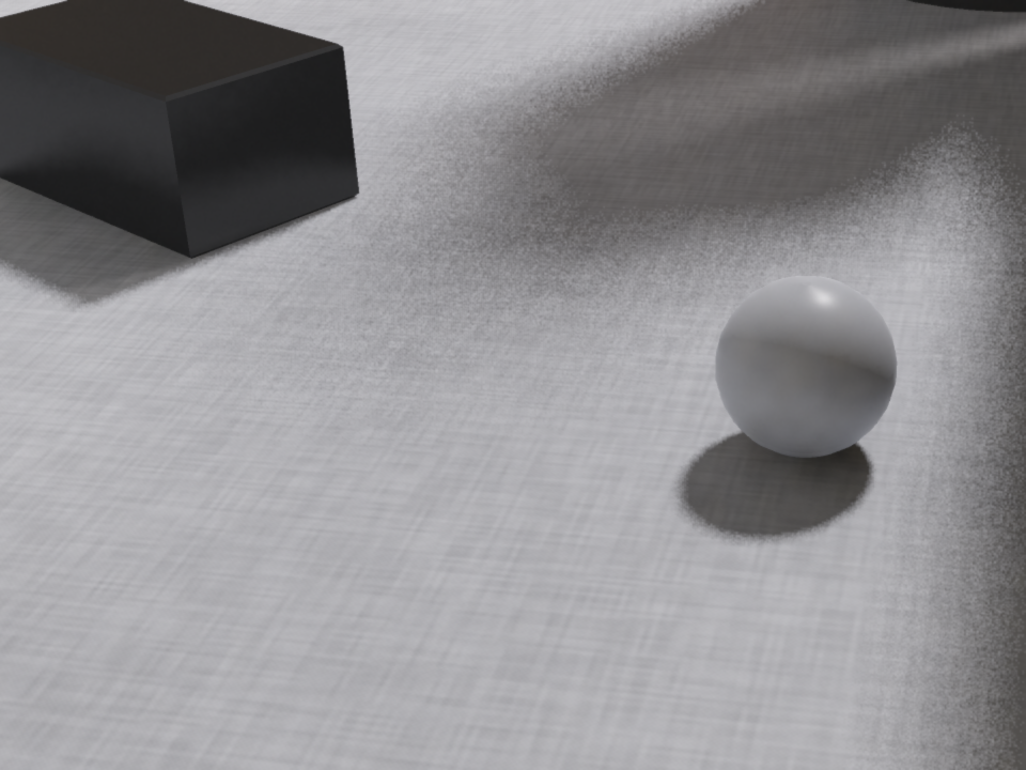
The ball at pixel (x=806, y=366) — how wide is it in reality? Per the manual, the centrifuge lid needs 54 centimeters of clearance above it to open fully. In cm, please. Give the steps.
Depth ≈ 24.6 cm
Edge pixels: (715, 366), (896, 366)
Size in pixels = 896 - 715 = 181 px
Focal length ≈ 1800 px
True size = depth * size in pixels / focal length = 24.6 * 181 / 1800 = 2.5 cm
